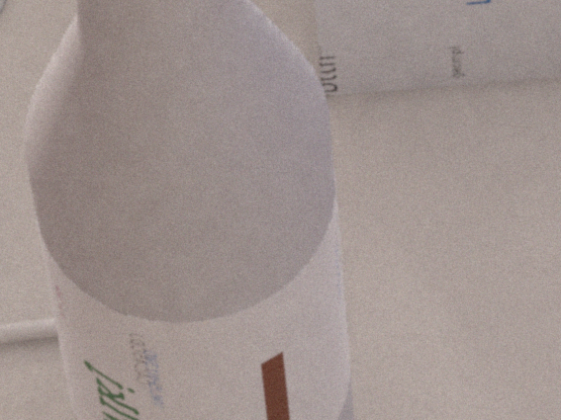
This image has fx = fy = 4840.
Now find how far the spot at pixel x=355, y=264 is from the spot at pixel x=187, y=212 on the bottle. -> Roughly 16.9 centimetres in a straight line.
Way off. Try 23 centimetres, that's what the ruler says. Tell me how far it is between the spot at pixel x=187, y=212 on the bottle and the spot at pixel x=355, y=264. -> I get 23 centimetres.
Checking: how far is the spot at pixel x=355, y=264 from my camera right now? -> The camera is 147.5 centimetres from the spot at pixel x=355, y=264.
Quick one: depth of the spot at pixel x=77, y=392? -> 136.6 centimetres from the camera.
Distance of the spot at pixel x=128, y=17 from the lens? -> The depth is 119.8 centimetres.
